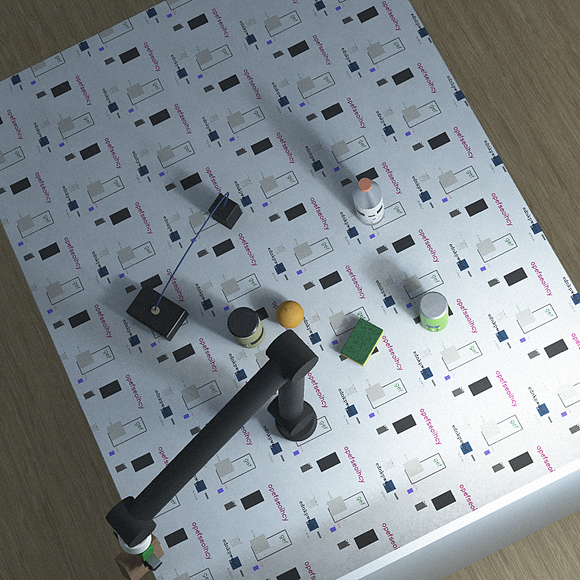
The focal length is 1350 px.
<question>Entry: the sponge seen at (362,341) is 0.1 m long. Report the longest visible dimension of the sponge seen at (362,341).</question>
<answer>0.1 m</answer>
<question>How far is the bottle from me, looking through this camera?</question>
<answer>3.22 m</answer>
